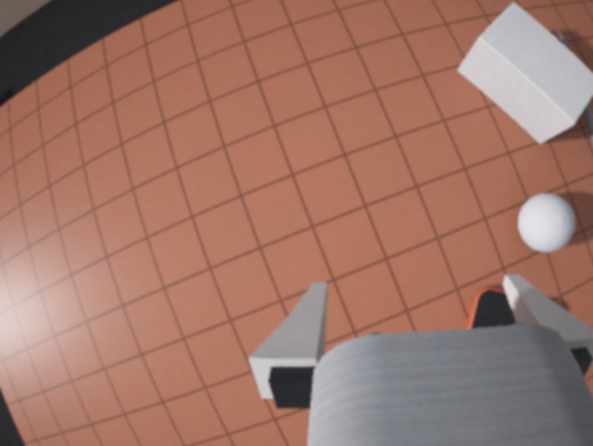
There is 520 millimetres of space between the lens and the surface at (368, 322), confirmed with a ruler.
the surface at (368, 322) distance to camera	520 millimetres
